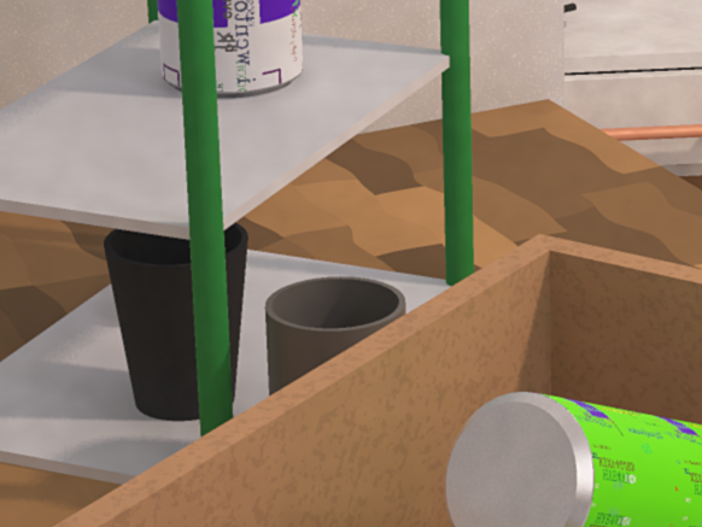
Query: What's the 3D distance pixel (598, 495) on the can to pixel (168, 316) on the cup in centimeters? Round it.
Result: 46 centimetres
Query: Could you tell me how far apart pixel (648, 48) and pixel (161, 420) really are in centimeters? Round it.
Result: 116 centimetres
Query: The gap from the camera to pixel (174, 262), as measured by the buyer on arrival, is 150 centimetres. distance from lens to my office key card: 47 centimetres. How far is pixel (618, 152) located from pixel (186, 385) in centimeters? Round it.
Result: 44 centimetres
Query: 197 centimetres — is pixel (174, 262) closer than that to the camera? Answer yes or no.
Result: yes
